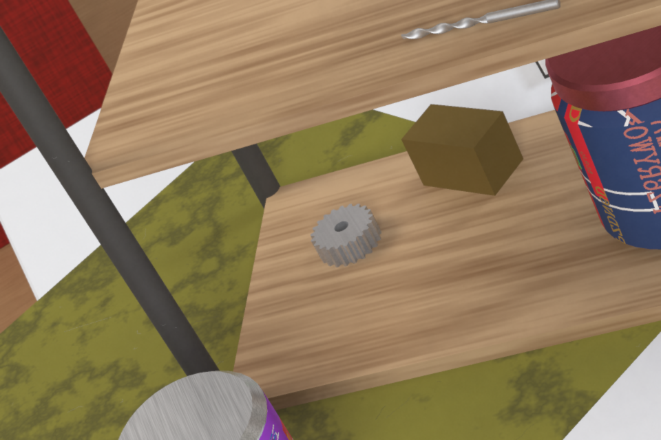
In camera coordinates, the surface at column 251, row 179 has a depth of 36 in.
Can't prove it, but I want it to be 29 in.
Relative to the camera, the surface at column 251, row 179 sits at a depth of 36 in.
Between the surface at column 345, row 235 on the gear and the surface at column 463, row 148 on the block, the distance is 3 in.
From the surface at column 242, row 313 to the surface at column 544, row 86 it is 9 in.
